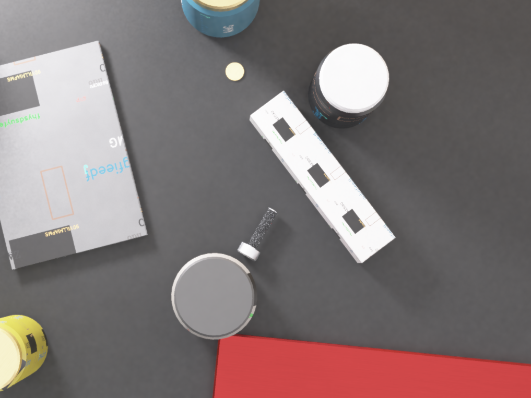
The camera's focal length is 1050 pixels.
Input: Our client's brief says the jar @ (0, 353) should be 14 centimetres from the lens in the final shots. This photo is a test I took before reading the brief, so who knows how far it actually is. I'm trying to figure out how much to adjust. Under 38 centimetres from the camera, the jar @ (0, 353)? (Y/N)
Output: N
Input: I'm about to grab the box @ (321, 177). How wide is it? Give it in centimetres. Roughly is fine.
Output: 5
